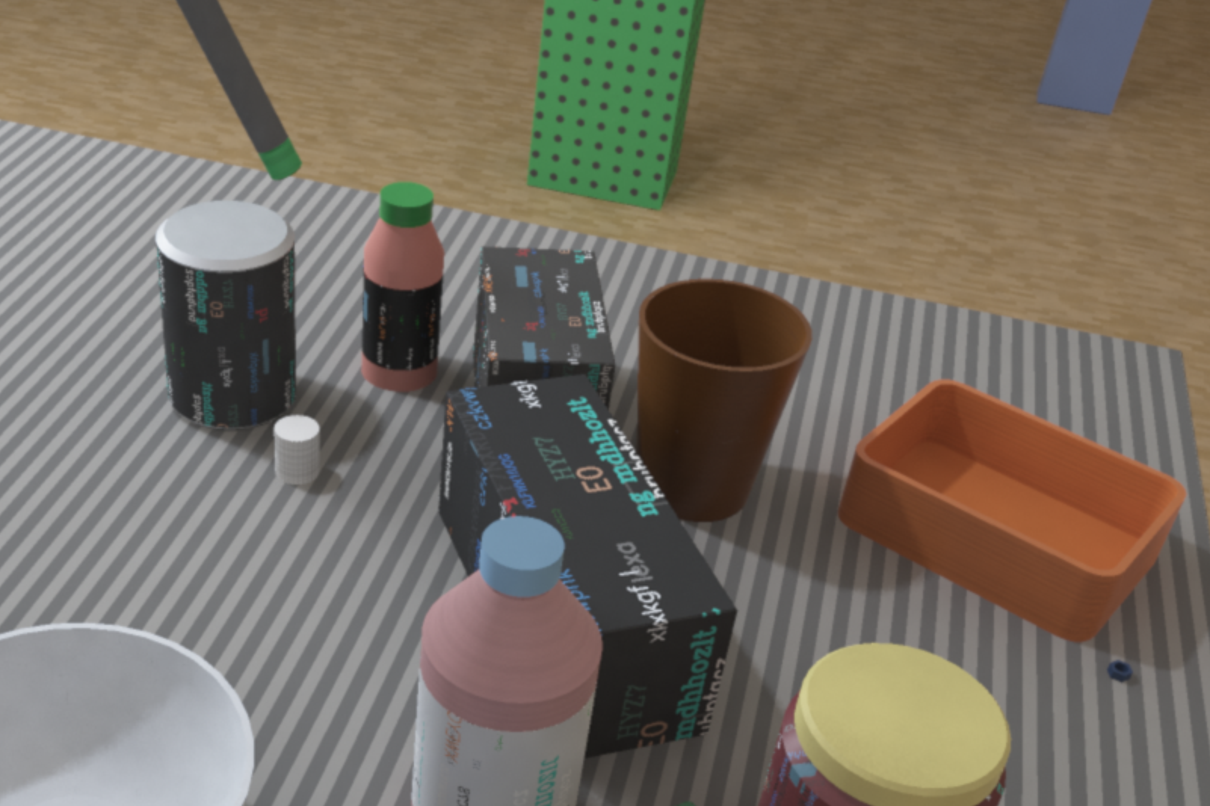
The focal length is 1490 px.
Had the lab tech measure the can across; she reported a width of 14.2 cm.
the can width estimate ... 14.2 cm.
